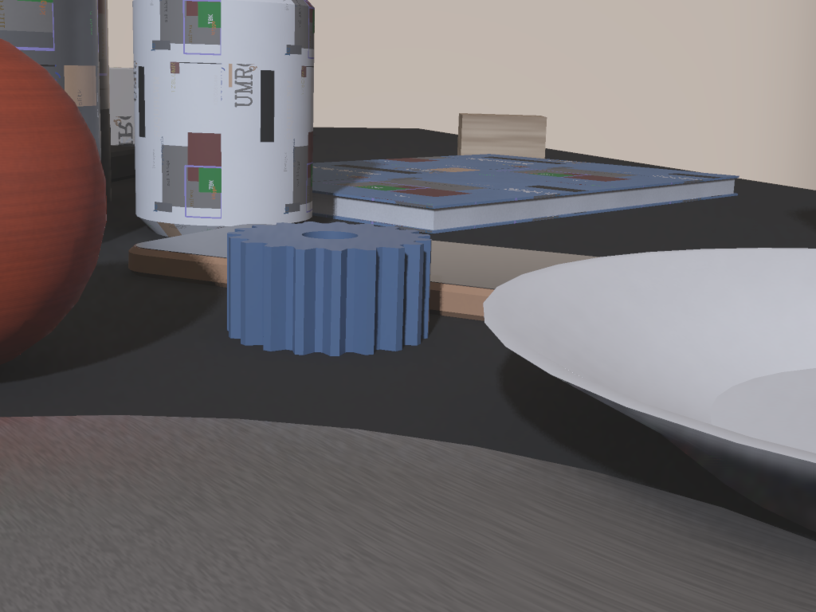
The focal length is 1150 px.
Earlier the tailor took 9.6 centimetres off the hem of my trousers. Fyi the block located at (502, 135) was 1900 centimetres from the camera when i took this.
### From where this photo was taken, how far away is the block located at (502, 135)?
I think there's been a mix-up: it looks like 74.9 centimetres, not 1900 centimetres.

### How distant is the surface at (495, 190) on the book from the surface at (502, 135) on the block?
About 26.2 centimetres

